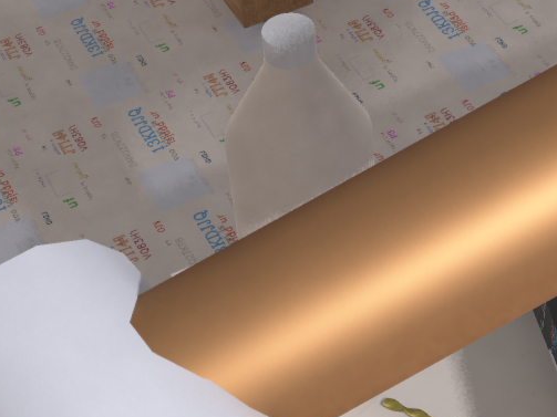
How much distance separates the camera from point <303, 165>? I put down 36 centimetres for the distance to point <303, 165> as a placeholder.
93.4 centimetres
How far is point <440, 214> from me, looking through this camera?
51.4 centimetres
